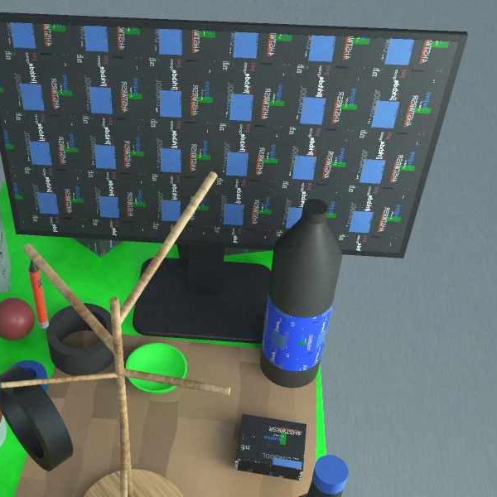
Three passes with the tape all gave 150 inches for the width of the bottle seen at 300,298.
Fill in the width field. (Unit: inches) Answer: I think there's been a mix-up: it looks like 3.3 inches, not 150 inches.
